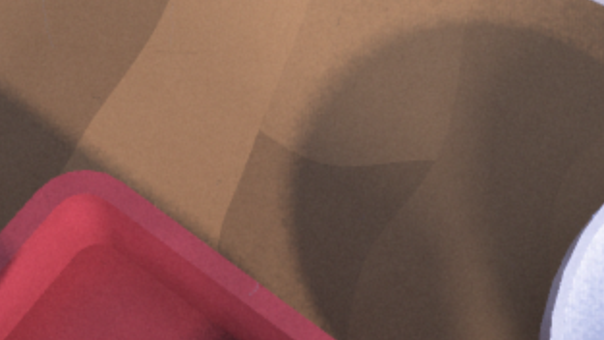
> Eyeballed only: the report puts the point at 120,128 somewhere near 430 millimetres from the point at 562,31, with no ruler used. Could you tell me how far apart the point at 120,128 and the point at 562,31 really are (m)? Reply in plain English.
Straight-line distance, the point at 120,128 to the point at 562,31: 0.155 m.
